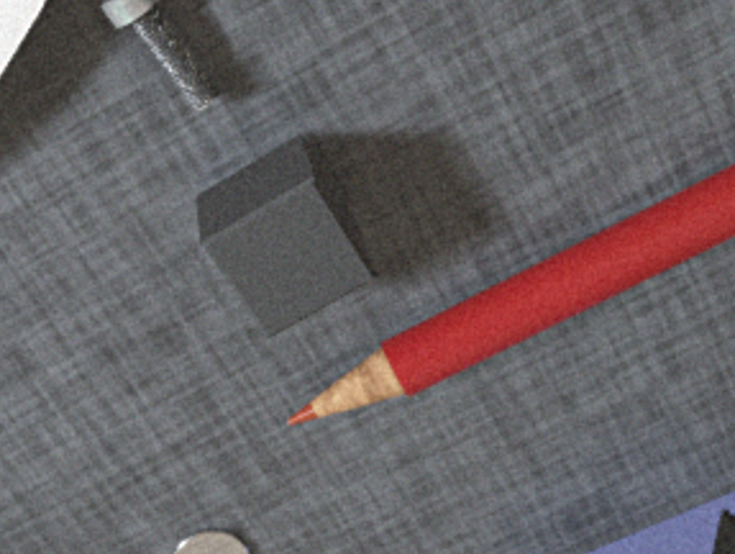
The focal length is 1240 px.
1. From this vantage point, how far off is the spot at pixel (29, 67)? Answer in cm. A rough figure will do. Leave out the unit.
25
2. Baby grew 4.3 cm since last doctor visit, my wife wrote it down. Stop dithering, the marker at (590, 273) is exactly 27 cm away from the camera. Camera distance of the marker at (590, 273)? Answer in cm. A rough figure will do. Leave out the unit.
27
